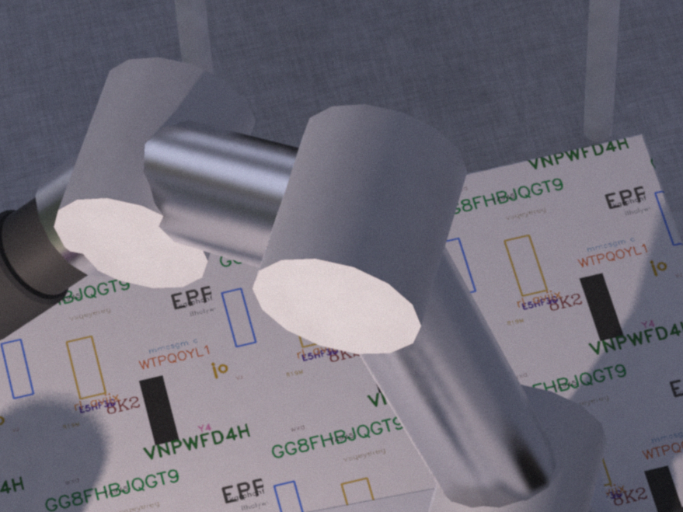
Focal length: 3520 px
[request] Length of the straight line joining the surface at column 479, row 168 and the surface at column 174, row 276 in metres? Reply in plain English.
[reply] Between the surface at column 479, row 168 and the surface at column 174, row 276, the distance is 1.19 m.
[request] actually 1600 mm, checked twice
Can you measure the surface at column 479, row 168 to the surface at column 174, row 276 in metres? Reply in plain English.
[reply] Measured in 3D, the distance from the surface at column 479, row 168 to the surface at column 174, row 276 is 1.6 m.
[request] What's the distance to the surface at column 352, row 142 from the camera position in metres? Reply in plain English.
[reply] The z-distance from the camera to the surface at column 352, row 142 is 2.73 m.
